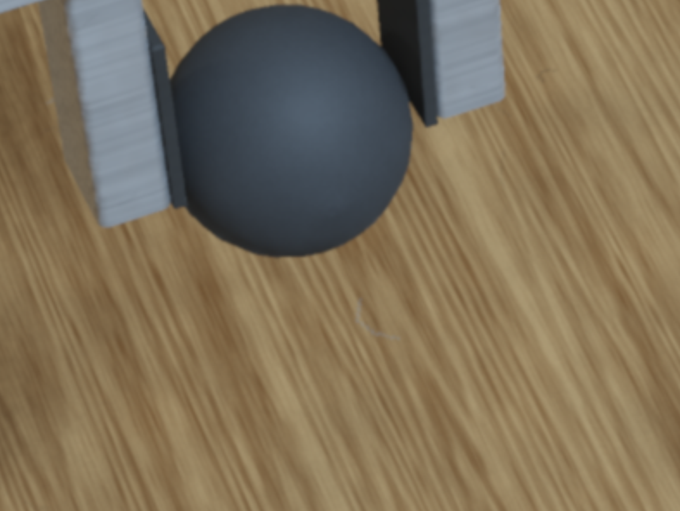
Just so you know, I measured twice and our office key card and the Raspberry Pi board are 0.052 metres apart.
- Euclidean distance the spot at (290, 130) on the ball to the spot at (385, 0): 0.03 metres
